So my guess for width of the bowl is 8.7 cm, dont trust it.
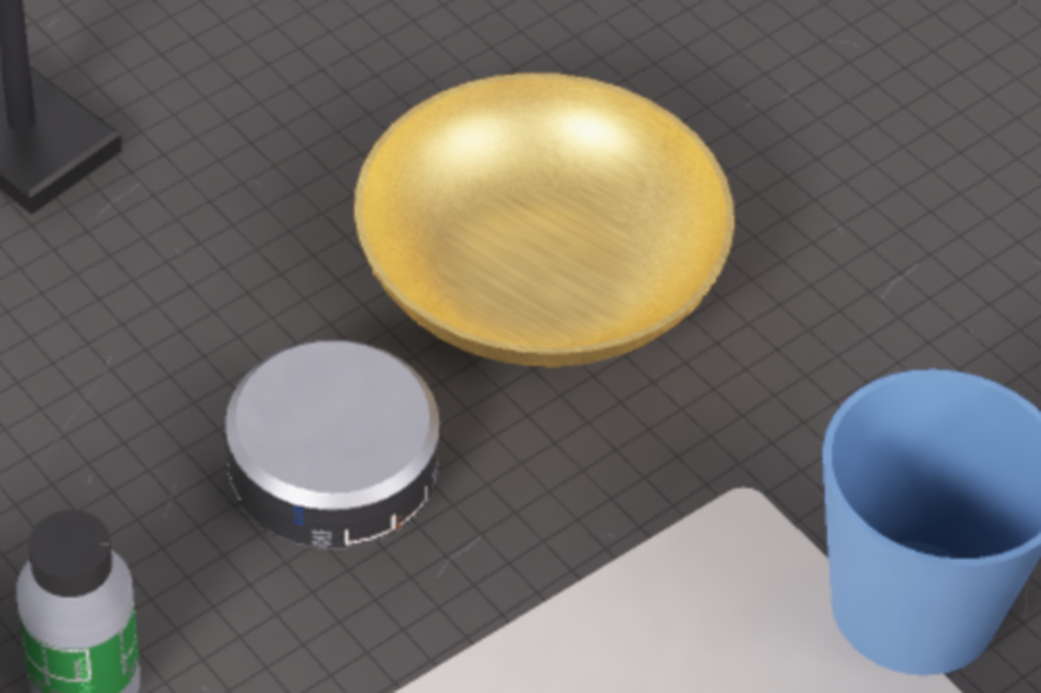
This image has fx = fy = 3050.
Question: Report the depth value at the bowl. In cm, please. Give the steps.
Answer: True span ~ 15.9 cm
Edges: (355, 219), (733, 219)
Span in the image = 733 - 355 = 378 px
Distance = focal length * true span / span in the image = 3050 * 15.9 / 378 = 128.3 cm
